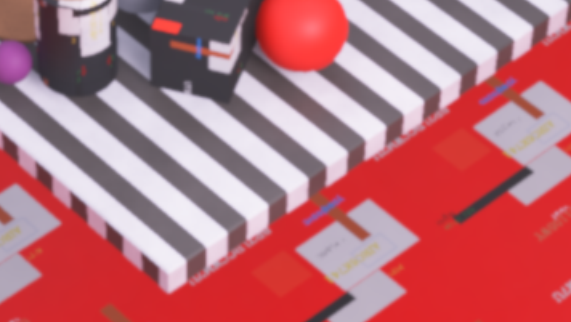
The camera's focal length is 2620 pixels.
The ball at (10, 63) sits 8 ft from the camera.
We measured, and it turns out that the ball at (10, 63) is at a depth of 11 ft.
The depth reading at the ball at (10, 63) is 11 ft.
